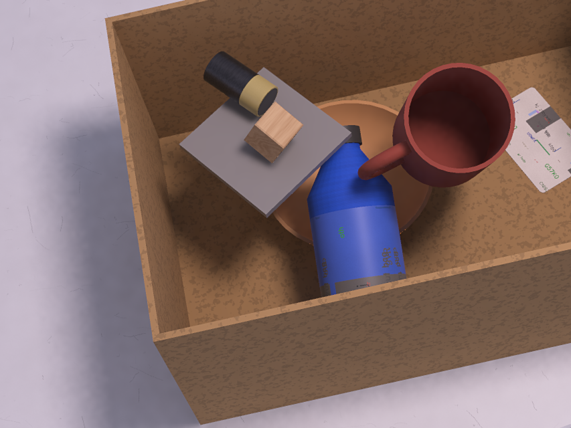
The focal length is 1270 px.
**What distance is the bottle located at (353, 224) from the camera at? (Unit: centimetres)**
90

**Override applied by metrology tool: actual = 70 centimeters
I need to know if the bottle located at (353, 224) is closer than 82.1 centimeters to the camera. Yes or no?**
Yes

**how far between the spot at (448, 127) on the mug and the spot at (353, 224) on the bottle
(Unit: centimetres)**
8.4

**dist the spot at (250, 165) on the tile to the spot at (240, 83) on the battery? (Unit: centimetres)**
4.6

